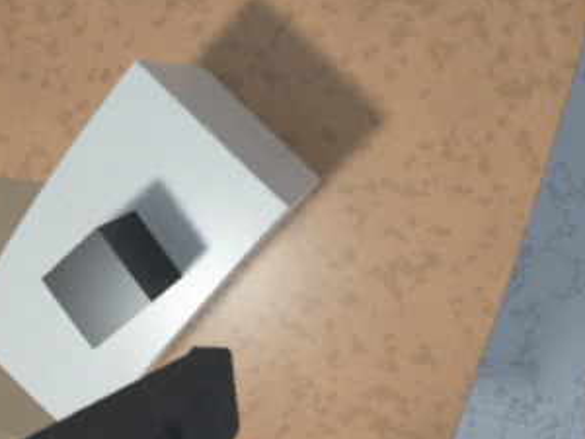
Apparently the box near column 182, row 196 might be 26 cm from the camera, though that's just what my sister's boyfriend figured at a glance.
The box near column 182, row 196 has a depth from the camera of 27.9 cm.
